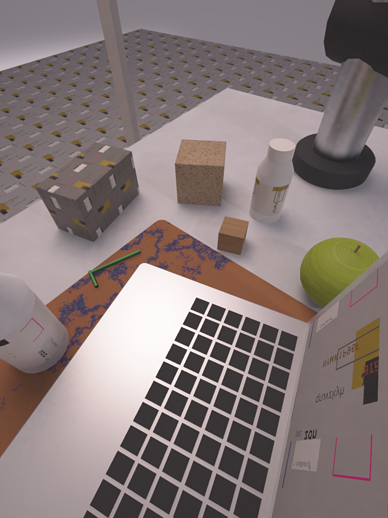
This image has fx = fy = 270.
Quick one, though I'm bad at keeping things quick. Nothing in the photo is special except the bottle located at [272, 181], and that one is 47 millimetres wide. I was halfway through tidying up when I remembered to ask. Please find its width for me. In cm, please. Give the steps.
True span ≈ 4.7 cm (your figure)
There's nothing to calculate: the width is 4.7 cm.
